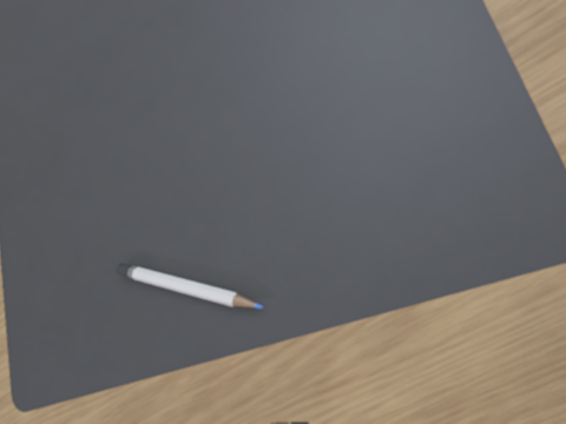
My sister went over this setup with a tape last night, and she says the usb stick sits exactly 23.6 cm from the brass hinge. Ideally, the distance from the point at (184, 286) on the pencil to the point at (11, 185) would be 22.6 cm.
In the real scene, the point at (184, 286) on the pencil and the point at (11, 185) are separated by 19.2 cm, point to point.
